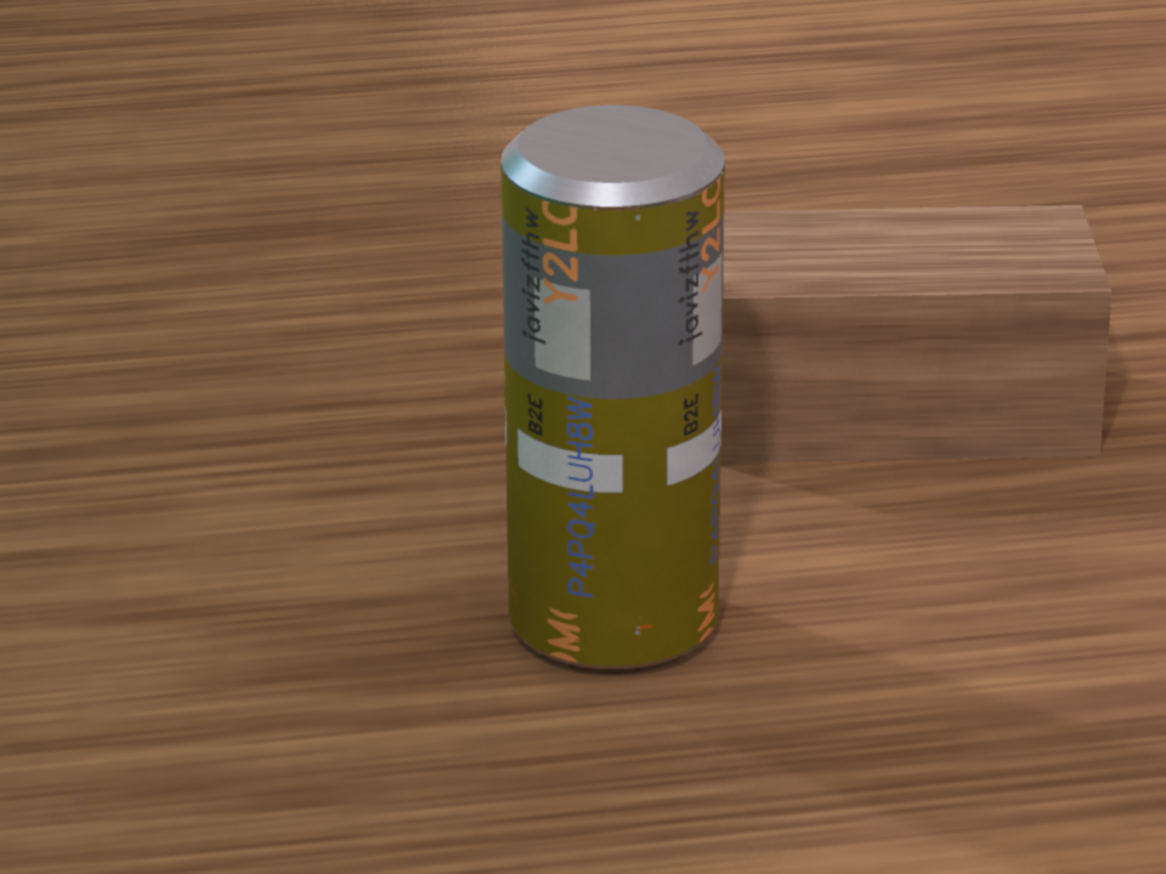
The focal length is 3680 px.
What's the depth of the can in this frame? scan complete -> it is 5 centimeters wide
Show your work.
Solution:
Actual size ≈ 5.0 cm, as given
Opposite edges: (504, 389), (720, 389)
Size in the image = 720 - 504 = 216 px
Distance from the camera = focal length × actual size / size in the image = 3680 × 5.0 / 216 = 85.2 cm
